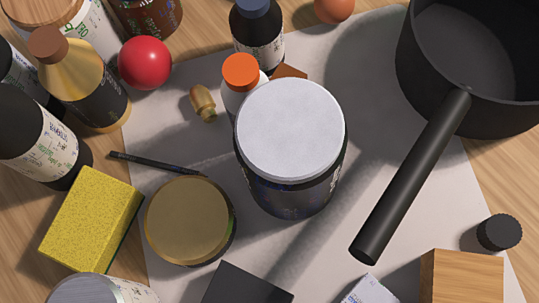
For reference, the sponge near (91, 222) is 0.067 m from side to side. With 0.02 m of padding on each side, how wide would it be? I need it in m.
0.107 m.
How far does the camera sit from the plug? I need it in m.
Roughly 0.54 m.
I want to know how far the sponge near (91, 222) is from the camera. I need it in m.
Roughly 0.499 m.
